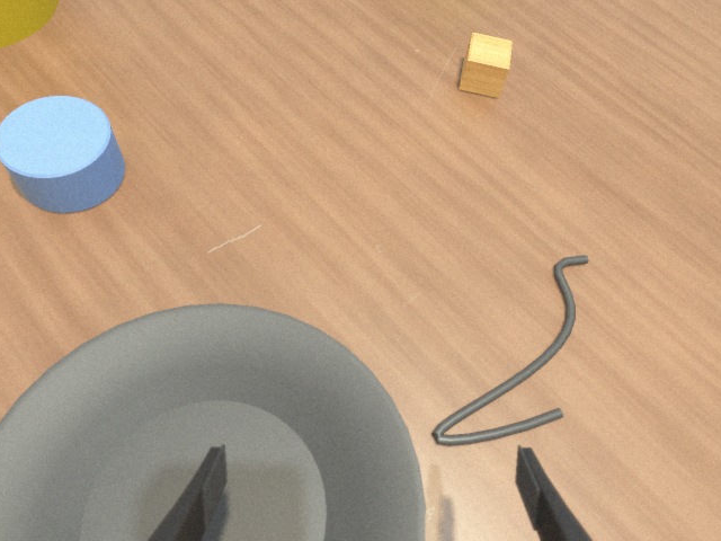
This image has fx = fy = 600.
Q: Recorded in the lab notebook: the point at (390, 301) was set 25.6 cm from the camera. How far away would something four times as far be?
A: 102.4 cm
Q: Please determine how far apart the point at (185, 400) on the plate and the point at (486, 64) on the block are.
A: 21.6 cm
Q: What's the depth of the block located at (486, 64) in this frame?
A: 30.4 cm
